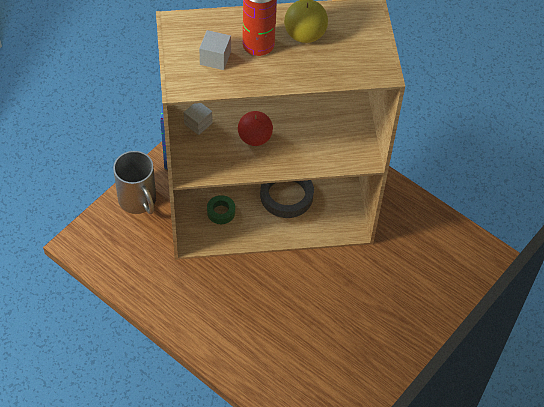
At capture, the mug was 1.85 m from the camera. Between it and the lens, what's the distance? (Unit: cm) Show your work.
Depth = 185.0 cm (given)
Answer: 185.0 cm
